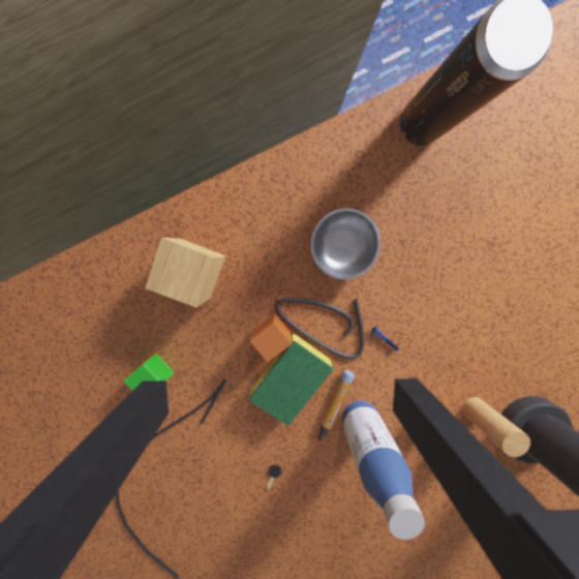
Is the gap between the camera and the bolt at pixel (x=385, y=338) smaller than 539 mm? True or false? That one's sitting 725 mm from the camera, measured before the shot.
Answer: false
